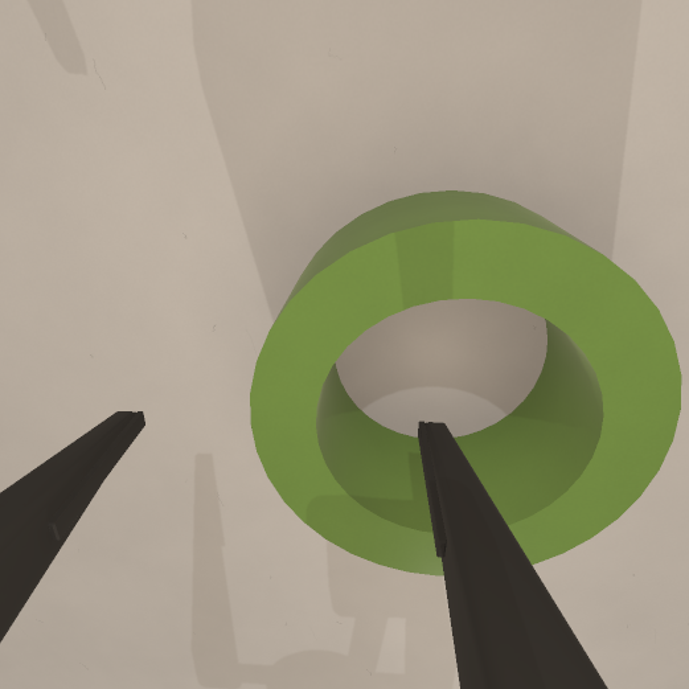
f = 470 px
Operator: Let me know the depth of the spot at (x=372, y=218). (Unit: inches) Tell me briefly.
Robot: The z-distance from the camera to the spot at (x=372, y=218) is 5.3 inches.
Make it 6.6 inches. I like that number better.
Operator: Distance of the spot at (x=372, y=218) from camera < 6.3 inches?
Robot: Yes
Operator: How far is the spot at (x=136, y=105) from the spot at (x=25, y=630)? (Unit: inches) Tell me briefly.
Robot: The spot at (x=136, y=105) and the spot at (x=25, y=630) are 11.3 inches apart.
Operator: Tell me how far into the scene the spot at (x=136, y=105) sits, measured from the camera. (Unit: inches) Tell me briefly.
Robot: The spot at (x=136, y=105) sits 5.7 inches from the camera.
